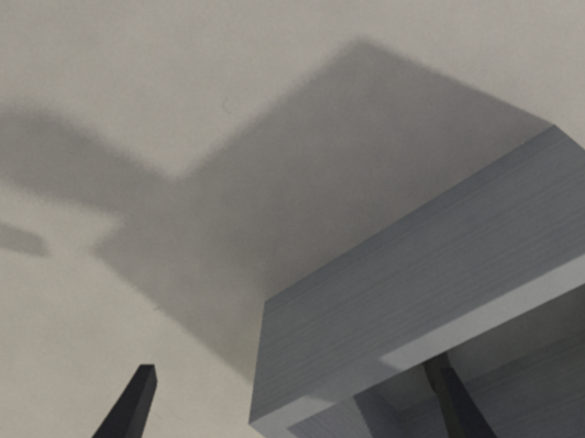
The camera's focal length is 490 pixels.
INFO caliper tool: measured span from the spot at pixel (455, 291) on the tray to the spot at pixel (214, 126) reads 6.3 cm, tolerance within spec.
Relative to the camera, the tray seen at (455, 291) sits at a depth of 9.2 cm.
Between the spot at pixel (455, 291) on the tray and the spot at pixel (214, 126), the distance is 6.3 cm.
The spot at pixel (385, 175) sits 11.6 cm from the camera.
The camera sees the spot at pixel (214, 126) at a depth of 11.1 cm.
